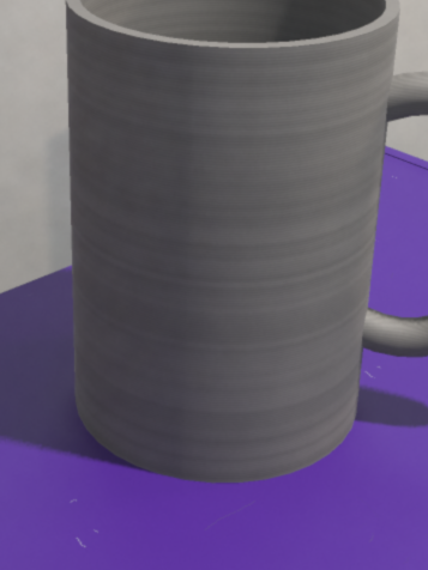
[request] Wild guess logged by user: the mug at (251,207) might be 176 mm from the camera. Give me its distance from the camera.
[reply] 245 mm.
